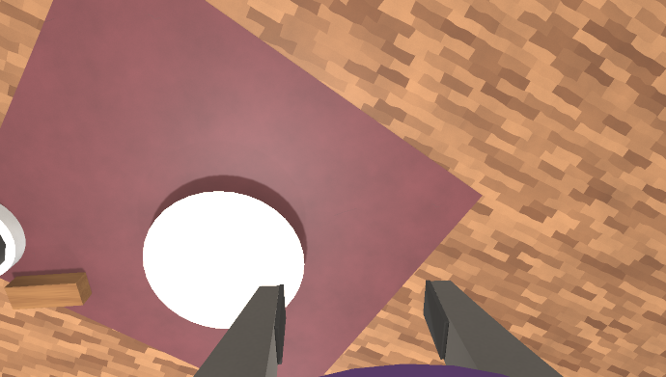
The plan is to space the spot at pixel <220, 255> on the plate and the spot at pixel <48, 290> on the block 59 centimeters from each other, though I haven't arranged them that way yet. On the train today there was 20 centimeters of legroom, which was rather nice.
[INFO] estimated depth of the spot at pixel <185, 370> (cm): 50
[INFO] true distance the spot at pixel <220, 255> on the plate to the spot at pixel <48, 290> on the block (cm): 18
